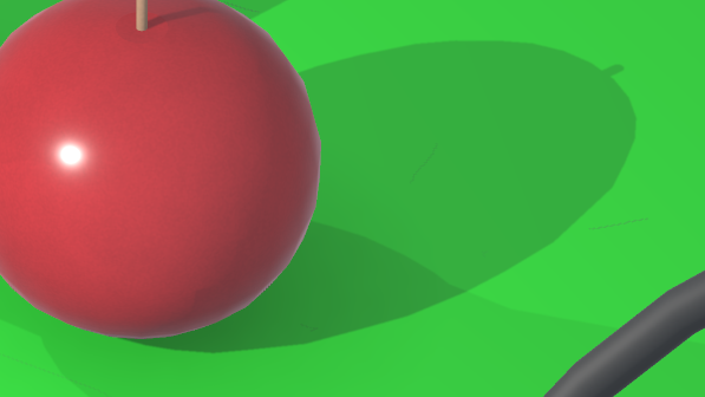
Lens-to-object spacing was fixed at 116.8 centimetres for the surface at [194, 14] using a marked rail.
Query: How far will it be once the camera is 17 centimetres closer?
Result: 99.8 centimetres
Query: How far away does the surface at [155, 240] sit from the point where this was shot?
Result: 114.8 centimetres
